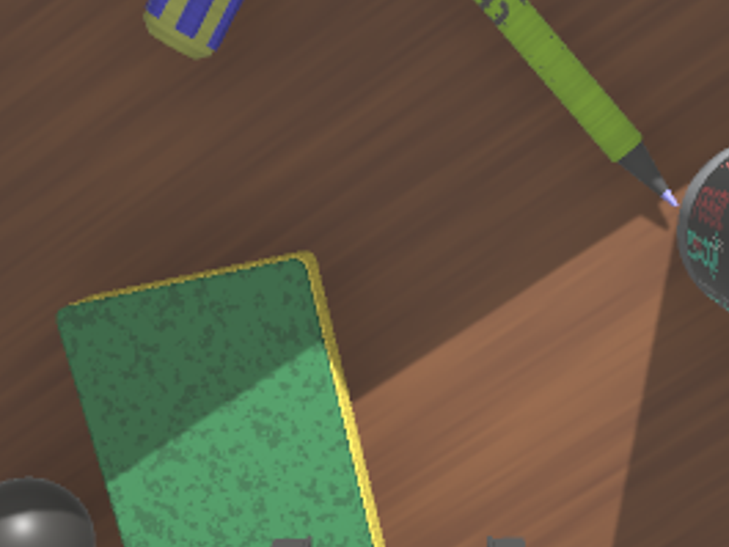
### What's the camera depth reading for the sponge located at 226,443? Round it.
about 12in

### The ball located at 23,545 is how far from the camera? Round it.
about 12in

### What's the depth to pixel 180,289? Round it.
about 12in

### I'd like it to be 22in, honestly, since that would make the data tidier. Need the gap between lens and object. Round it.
about 12in

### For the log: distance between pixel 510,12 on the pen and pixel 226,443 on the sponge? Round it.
about 6in

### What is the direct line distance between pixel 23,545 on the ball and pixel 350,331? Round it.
about 4in

